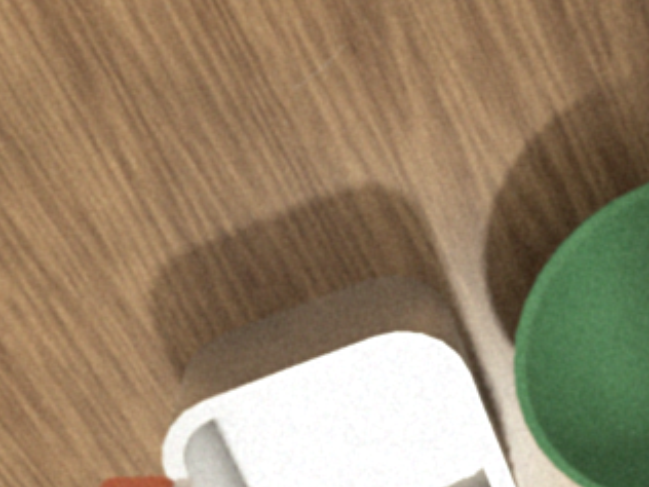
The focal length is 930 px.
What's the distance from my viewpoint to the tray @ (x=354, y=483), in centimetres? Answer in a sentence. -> The camera is separated from the tray @ (x=354, y=483) by 26.9 centimeters.
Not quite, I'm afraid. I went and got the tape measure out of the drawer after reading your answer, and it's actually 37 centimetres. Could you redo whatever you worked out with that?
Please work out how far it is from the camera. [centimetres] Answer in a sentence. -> Seen from the camera, the tray @ (x=354, y=483) lies at a depth of 37 centimeters.
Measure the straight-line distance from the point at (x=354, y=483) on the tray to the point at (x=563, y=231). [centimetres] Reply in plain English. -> Straight-line distance, the point at (x=354, y=483) on the tray to the point at (x=563, y=231): 12.9 centimeters.
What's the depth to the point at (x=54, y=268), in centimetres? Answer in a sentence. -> Relative to the camera, the point at (x=54, y=268) sits at a depth of 34.2 centimeters.
